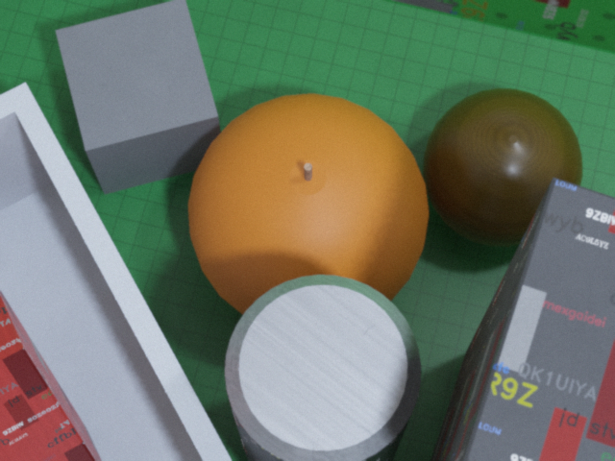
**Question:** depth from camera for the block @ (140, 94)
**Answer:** about 49.1 centimeters

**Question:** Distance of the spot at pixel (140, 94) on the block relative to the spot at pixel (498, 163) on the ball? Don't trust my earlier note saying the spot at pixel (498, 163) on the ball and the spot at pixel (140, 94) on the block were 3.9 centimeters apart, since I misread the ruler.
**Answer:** about 12.6 centimeters

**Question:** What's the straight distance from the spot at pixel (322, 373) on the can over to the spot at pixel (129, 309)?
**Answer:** about 9 centimeters

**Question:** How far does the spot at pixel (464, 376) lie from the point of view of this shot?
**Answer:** about 44.8 centimeters

